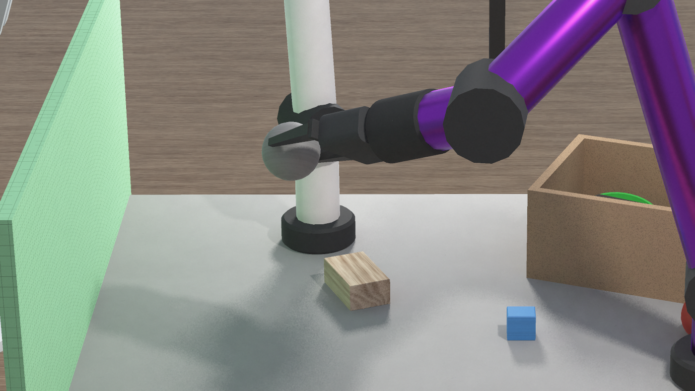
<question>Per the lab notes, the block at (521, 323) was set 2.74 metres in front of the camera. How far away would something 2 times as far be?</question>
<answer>5.48 metres</answer>
